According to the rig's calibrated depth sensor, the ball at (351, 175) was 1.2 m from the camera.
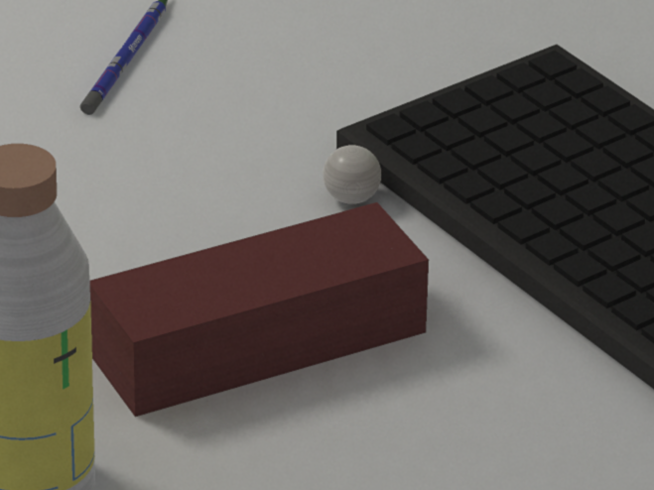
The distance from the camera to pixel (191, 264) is 1.13 m.
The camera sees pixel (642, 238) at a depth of 1.18 m.
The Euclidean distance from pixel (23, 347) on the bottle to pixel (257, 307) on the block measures 0.11 m.
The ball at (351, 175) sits 1.2 m from the camera.
